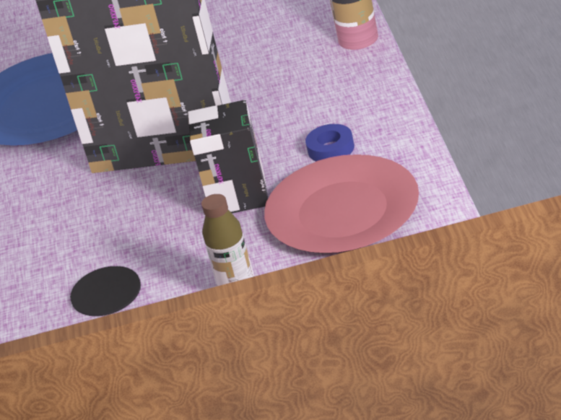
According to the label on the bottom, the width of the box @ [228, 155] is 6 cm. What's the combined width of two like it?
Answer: 12 cm
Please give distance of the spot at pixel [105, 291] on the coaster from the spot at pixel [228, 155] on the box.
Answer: around 17 cm
